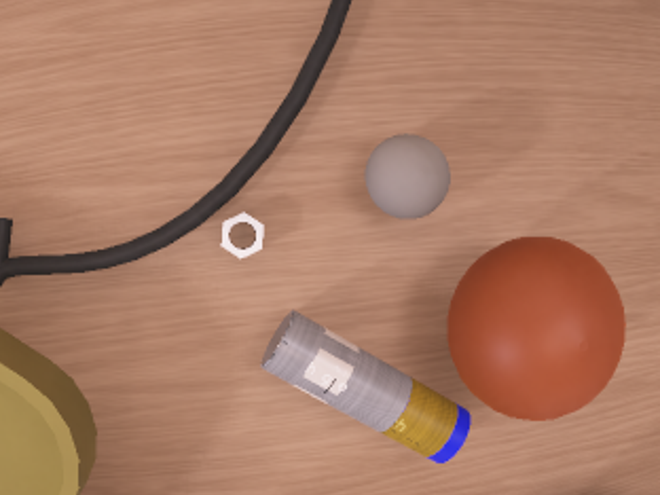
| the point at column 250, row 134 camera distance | 7.8 inches |
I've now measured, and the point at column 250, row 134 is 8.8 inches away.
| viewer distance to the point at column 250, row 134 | 8.8 inches |
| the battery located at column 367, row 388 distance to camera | 8.3 inches |
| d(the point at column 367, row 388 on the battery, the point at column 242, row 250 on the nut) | 2.6 inches |
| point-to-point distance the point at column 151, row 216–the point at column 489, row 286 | 4.8 inches |
